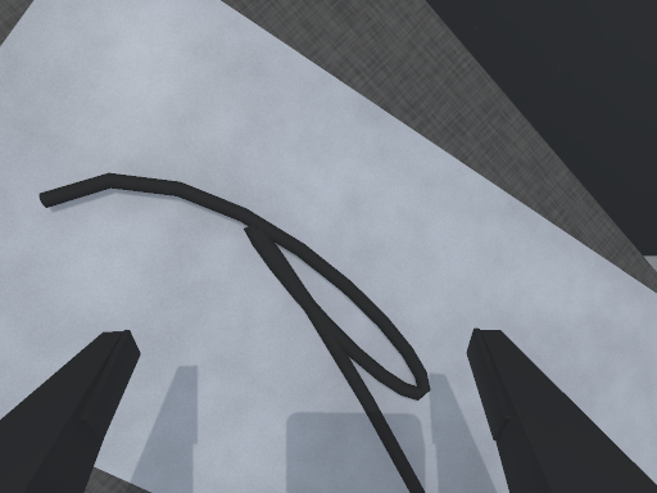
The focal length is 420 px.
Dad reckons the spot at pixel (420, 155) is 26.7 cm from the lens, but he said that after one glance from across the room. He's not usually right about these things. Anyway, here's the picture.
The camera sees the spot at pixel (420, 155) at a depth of 20.9 cm.
